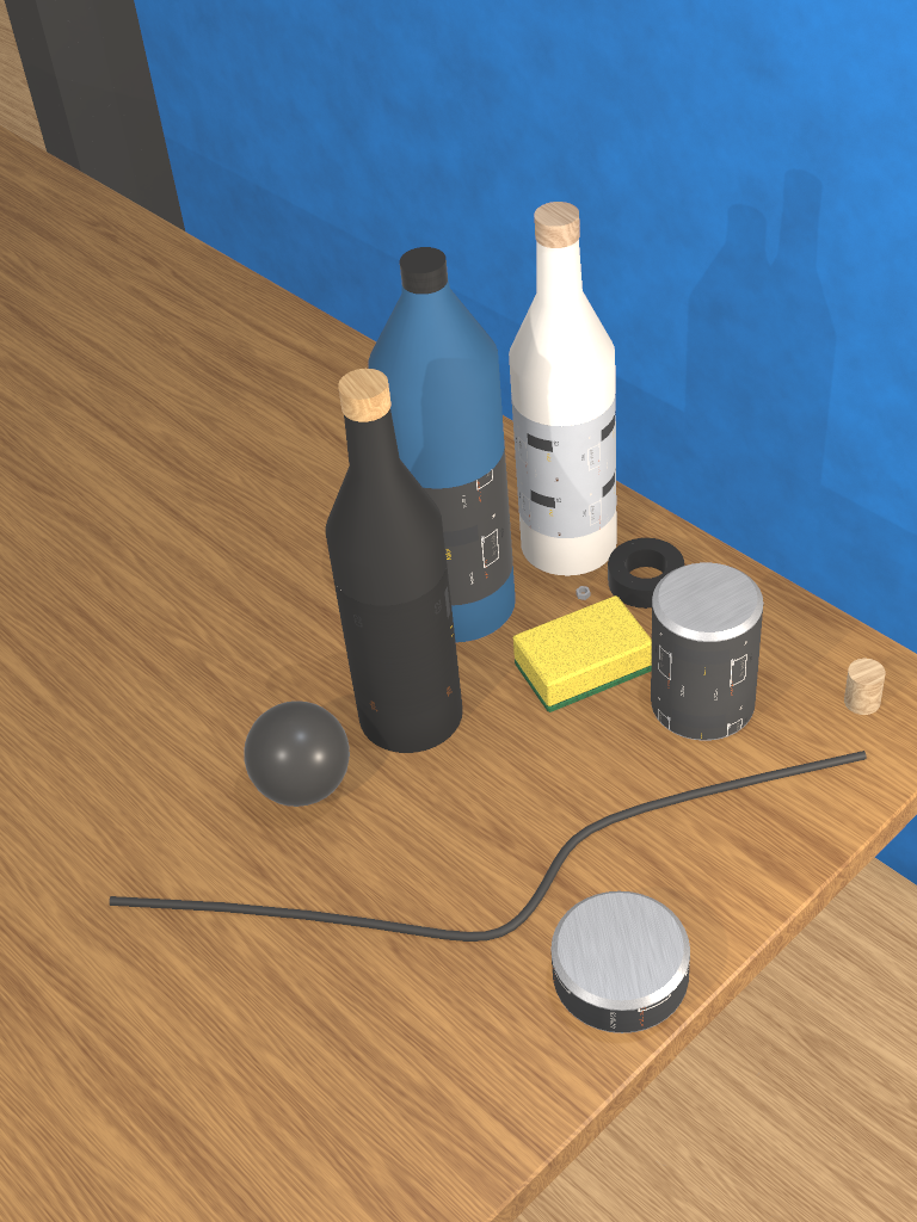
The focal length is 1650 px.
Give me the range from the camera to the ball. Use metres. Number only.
1.1
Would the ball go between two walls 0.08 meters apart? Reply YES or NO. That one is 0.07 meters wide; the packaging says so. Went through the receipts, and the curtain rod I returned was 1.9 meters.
YES.
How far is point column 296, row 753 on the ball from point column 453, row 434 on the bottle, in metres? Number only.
0.23
